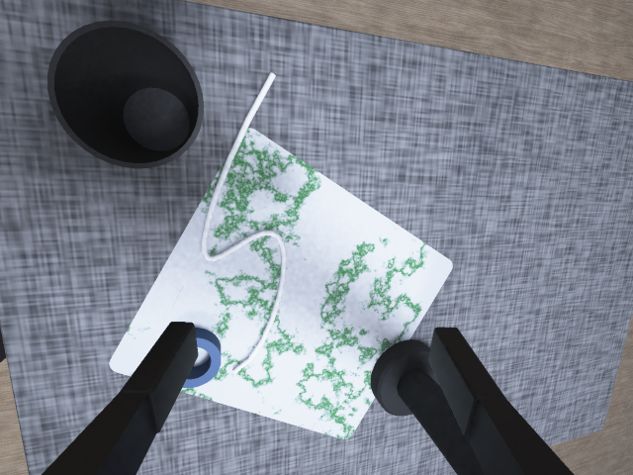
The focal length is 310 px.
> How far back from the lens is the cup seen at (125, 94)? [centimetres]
22.9cm
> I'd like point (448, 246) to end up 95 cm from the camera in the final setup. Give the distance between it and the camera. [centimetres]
36cm
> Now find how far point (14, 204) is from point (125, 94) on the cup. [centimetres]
11.8cm
